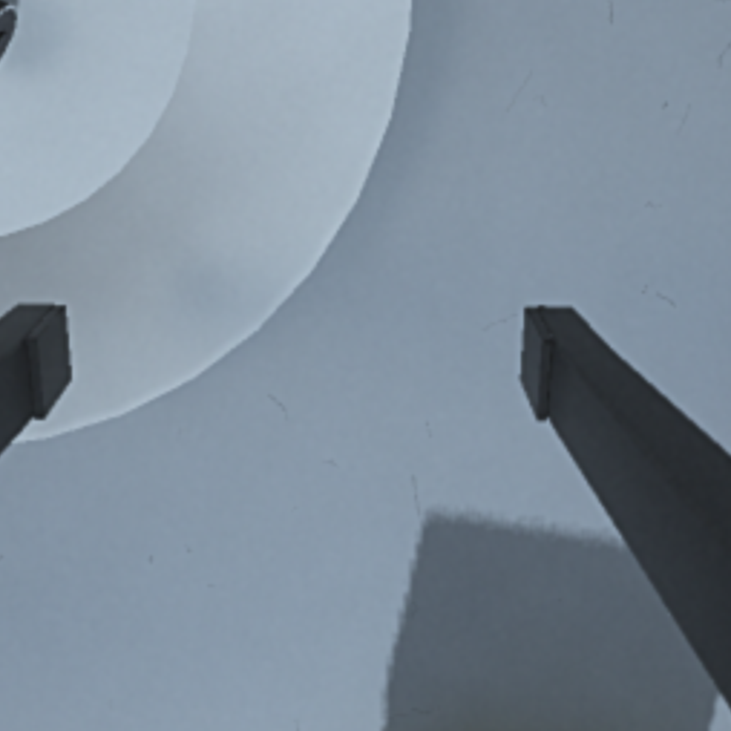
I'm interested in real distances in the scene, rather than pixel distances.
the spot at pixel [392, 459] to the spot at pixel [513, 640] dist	6.8 cm.
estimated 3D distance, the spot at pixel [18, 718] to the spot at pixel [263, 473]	10.8 cm.
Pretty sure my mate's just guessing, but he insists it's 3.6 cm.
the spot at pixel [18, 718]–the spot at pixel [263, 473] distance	10.8 cm.
